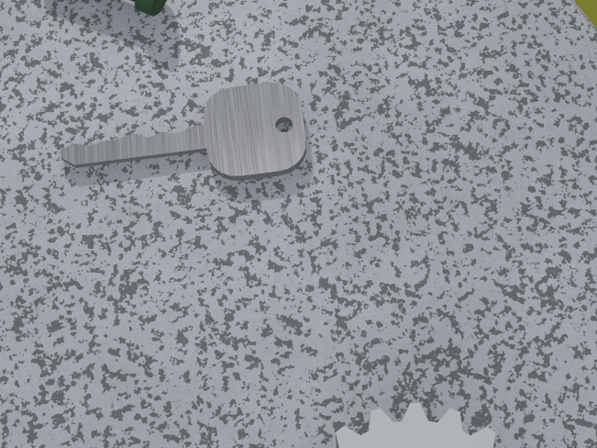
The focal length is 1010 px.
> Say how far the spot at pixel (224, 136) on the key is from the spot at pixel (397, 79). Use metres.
~0.044 metres
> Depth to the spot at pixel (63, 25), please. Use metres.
0.252 metres from the camera.
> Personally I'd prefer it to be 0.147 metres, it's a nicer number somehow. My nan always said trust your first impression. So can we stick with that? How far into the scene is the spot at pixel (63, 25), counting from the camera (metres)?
0.252 metres, roughly.
